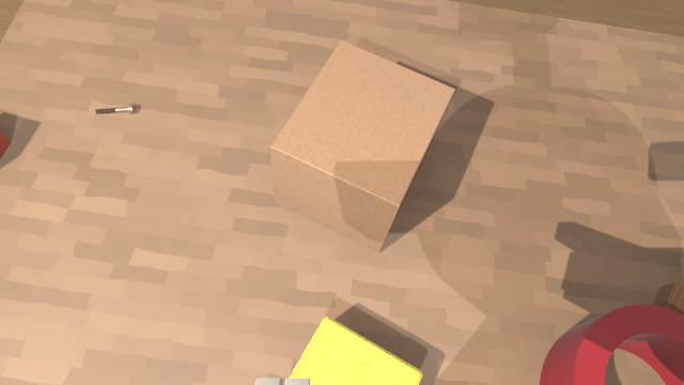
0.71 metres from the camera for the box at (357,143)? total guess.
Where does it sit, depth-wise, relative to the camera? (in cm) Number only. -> 32.4
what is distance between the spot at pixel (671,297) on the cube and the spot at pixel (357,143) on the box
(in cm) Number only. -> 25
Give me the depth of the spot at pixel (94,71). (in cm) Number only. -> 42.9
